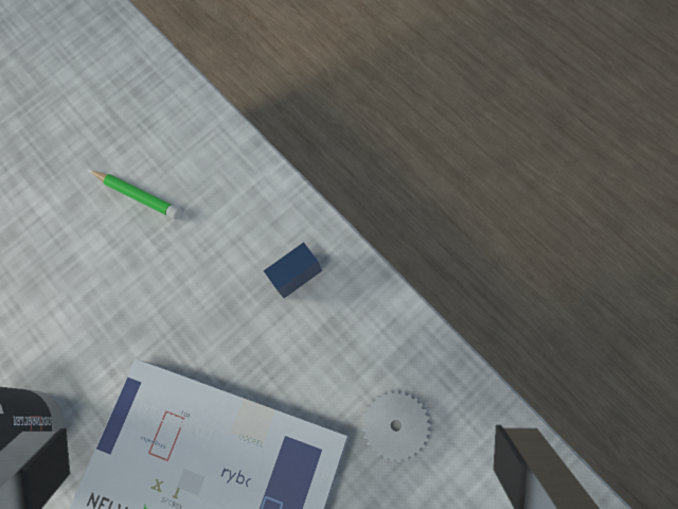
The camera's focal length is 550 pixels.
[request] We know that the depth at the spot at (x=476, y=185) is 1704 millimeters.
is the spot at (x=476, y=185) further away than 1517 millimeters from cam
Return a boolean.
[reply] True
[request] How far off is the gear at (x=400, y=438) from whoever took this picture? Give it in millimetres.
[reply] 490 millimeters
